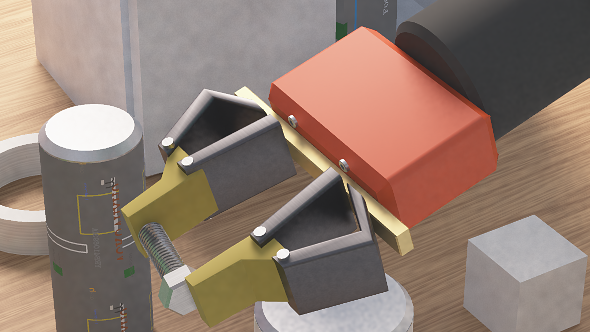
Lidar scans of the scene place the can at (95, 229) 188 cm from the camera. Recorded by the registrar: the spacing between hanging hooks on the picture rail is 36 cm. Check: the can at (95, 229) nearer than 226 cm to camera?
Yes.
